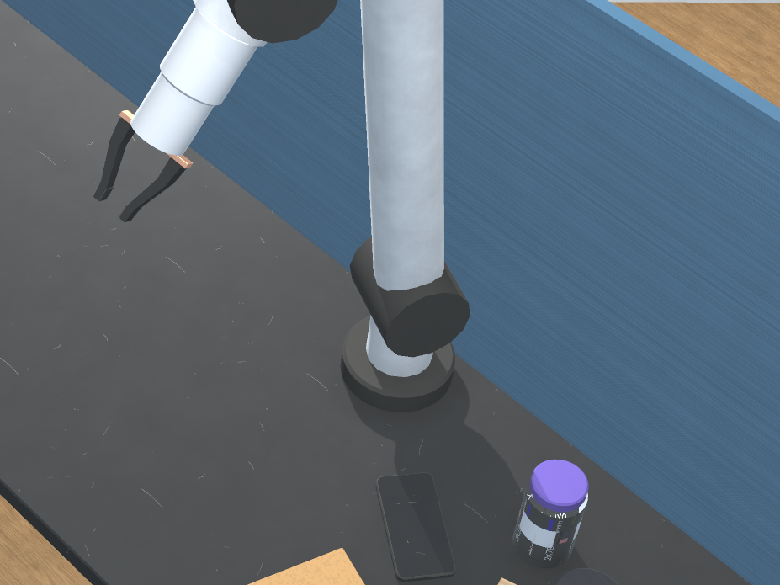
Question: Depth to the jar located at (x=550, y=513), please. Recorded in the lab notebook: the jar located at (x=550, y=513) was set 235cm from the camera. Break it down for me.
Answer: Depth ≈ 235.0 cm (as stated)
No estimate is needed, so the answer is 235.0 cm.
